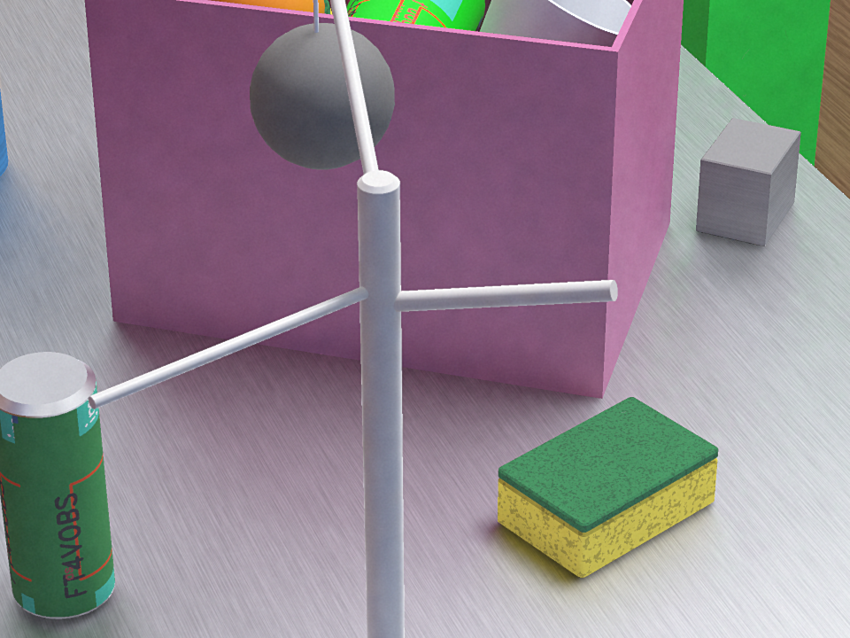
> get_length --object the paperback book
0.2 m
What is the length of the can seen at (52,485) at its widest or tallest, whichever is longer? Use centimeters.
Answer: 13.9
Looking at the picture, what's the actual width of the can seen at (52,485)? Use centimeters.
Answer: 5.1
